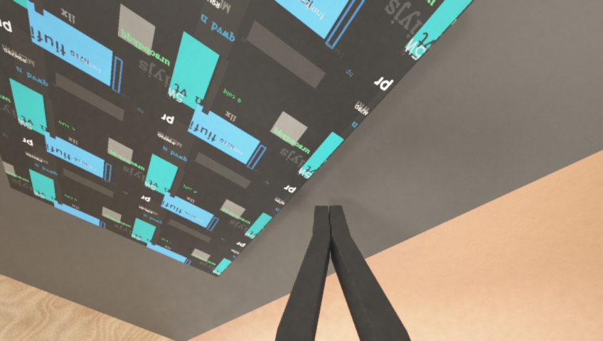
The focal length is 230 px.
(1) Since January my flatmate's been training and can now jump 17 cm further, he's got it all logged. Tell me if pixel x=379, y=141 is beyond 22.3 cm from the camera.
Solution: nope
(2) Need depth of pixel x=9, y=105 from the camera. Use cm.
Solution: 12.6
